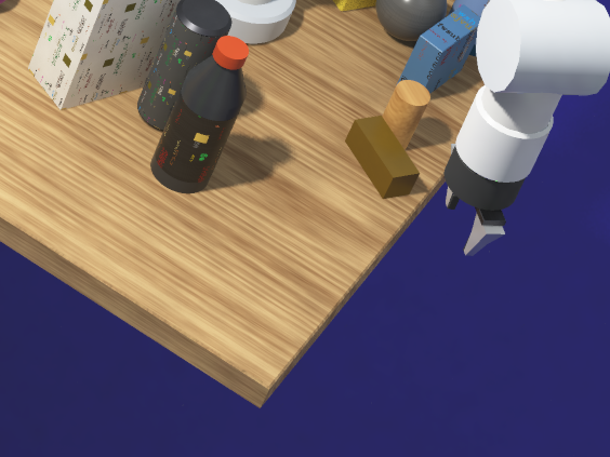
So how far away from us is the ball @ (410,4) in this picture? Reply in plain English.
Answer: The depth at the ball @ (410,4) is 3.47 m.
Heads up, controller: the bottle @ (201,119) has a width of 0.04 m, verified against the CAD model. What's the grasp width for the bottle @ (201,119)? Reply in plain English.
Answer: The bottle @ (201,119) measures 0.04 m across.
